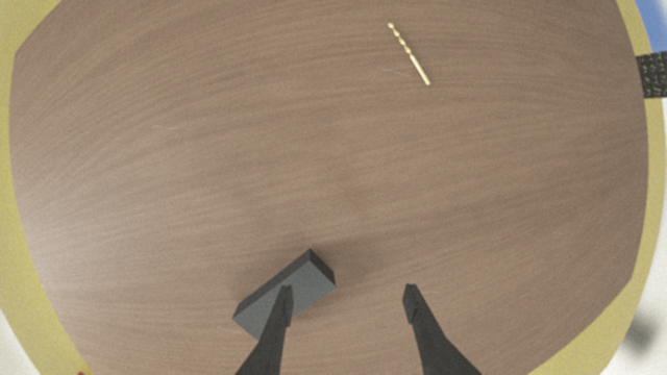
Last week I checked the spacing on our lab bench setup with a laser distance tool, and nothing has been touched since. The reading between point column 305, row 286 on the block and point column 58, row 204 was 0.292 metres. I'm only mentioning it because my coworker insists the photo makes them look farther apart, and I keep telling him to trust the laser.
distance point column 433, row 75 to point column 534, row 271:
0.235 metres.
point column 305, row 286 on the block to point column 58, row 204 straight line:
0.292 metres.
